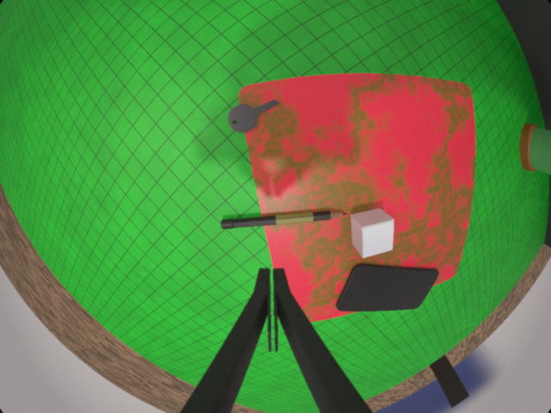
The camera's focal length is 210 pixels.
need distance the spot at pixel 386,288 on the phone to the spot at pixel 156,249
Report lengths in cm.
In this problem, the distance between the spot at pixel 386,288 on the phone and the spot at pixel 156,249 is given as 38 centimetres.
38
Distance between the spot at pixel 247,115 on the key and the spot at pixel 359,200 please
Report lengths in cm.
17.8
